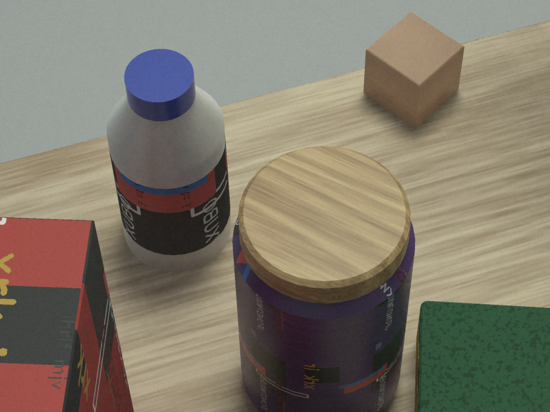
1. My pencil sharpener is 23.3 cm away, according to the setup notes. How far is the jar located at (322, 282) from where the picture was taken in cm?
54.3 cm
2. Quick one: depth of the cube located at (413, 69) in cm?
72.5 cm
